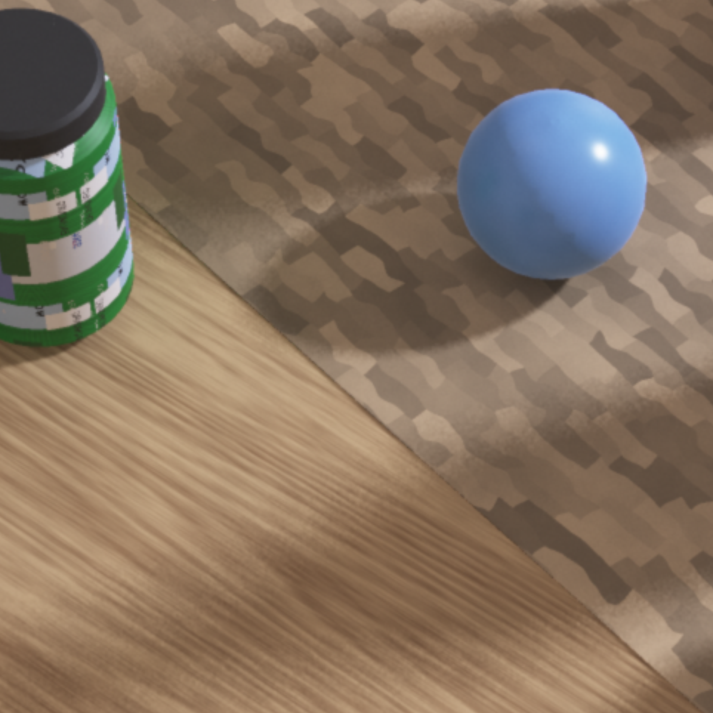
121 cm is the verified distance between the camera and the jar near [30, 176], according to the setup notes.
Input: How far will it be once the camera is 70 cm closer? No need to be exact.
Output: 51 cm
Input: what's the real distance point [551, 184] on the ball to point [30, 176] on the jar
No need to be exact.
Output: 22 cm
